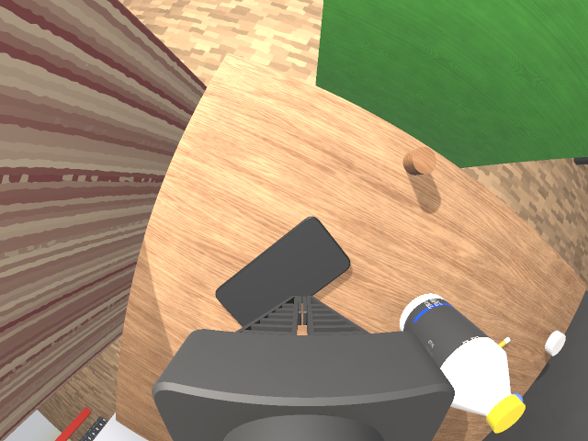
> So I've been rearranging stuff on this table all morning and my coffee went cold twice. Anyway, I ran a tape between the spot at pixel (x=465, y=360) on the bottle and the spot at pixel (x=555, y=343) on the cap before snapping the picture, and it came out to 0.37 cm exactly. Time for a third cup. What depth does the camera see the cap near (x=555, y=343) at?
The depth is 0.255 meters.
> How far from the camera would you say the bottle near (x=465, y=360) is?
Roughly 0.151 meters.
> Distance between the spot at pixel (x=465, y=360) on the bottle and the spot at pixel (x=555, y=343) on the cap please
0.37 cm can't be right. It looks like about 0.374 meters.
